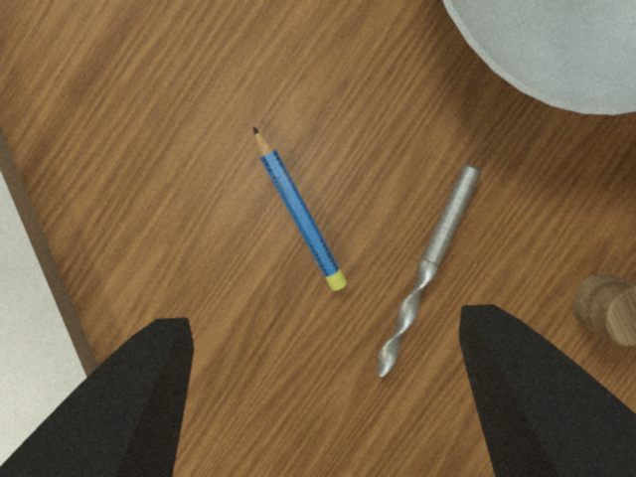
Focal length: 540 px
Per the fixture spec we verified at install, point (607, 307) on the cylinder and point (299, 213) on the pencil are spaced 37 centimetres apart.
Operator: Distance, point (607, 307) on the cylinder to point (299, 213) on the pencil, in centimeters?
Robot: 37
